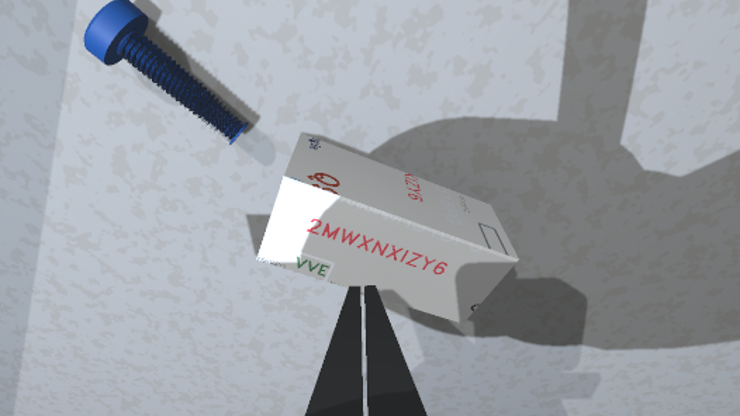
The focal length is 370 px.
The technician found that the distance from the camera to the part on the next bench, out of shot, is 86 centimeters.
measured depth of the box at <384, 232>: 11 centimeters
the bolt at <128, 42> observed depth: 10 centimeters
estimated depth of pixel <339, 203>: 11 centimeters
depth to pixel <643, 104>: 13 centimeters
